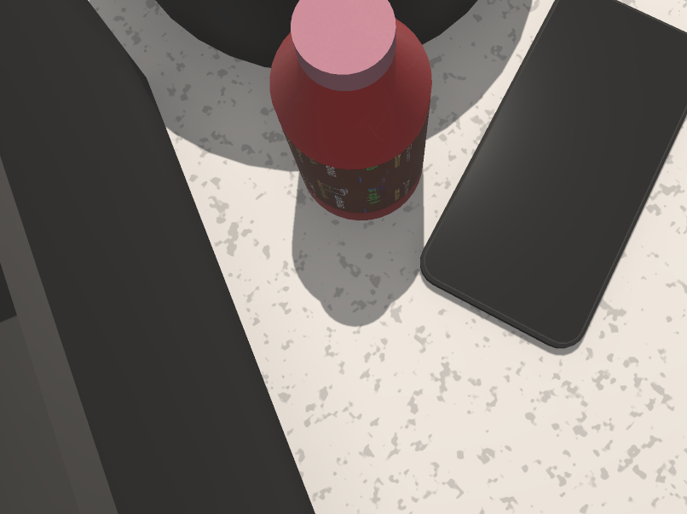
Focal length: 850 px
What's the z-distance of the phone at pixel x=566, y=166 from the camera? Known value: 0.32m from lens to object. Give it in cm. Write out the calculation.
Depth: about 32.0 cm (as stated)
No estimate is needed, so the answer is 32.0 cm.
